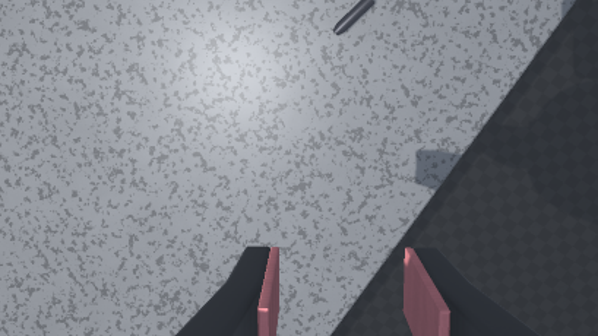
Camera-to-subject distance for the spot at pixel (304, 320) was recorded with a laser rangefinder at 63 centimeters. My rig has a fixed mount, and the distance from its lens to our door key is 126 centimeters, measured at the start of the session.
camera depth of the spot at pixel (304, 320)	63 centimeters
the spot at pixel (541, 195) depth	149 centimeters
